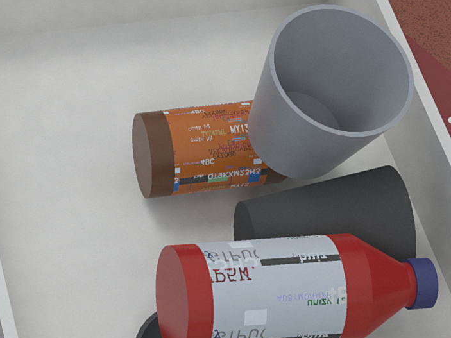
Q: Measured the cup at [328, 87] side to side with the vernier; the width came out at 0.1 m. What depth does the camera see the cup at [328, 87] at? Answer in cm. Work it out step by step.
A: Physical size = 10.0 cm, as given
Endpoints: (248, 137), (391, 34)
Apparent size = sqrt((391 - 248)^2 + (137 - 34)^2) = 176 px
Focal length ≈ 1980 px
Distance = focal length * physical size / apparent size = 1980 * 10.0 / 176 = 112.5 cm
